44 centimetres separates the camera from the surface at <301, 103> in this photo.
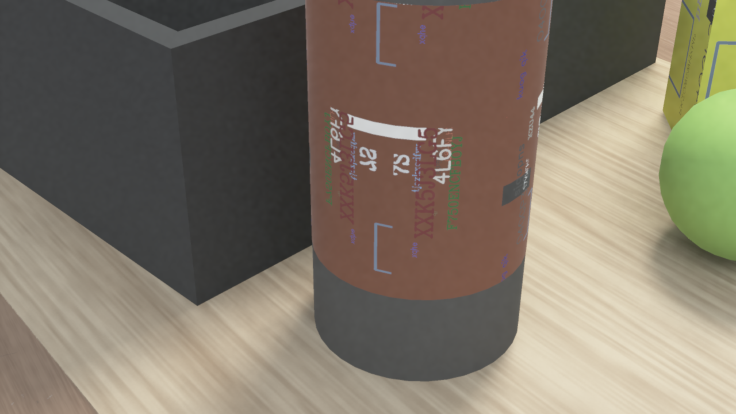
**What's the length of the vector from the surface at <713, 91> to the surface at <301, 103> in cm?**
roughly 23.2 centimetres

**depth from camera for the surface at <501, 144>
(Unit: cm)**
roughly 35.2 centimetres

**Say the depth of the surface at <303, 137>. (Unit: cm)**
roughly 44.9 centimetres

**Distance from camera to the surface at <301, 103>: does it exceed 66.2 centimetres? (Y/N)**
N

